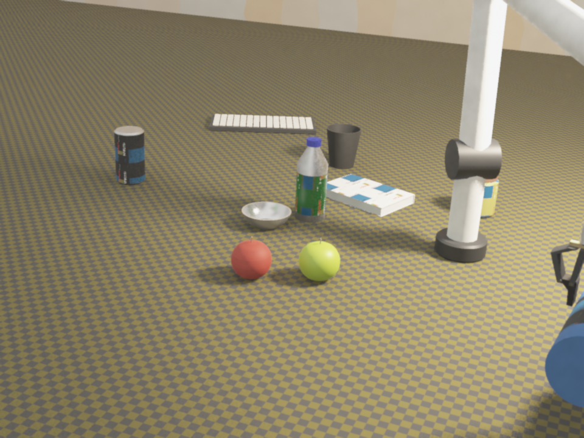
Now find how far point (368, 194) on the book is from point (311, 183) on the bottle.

0.193 metres

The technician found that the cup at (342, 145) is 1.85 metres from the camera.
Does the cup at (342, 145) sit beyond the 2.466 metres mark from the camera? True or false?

false

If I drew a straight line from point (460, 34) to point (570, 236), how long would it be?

2.216 metres

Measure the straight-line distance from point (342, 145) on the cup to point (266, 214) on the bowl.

0.364 metres

